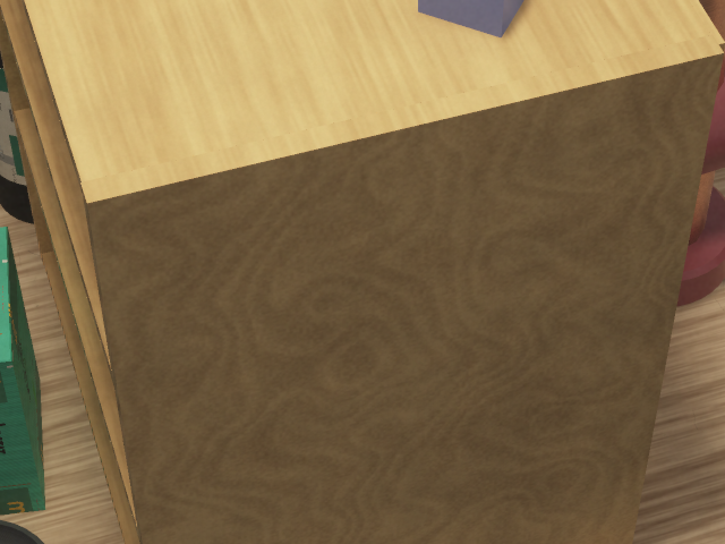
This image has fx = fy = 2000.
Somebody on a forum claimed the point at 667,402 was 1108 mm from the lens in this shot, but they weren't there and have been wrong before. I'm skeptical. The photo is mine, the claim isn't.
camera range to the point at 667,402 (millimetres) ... 1289
